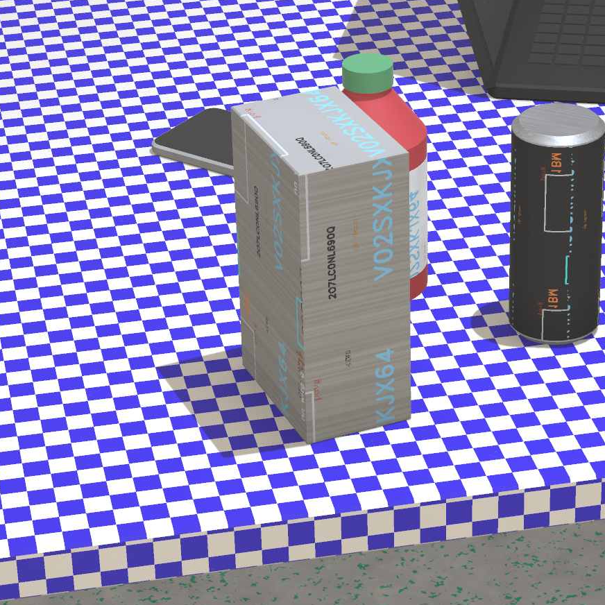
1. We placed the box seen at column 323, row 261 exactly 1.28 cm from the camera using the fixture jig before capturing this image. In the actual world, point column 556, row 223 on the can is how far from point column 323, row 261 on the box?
about 0.16 metres
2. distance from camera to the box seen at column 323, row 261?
That 1.28 cm doesn't fit this picture. I'd estimate 1.28 metres.
